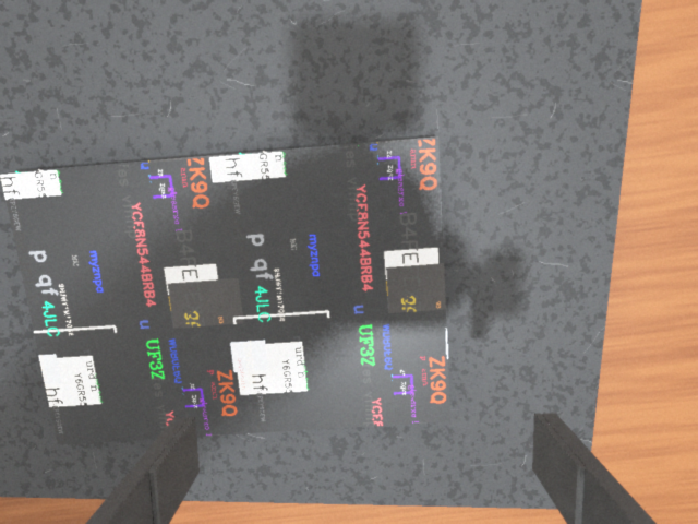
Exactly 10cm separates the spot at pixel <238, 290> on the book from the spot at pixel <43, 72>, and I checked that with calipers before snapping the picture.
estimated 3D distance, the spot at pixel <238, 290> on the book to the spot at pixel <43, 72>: 10cm
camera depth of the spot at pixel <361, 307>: 16cm
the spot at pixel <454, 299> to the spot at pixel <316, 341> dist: 5cm
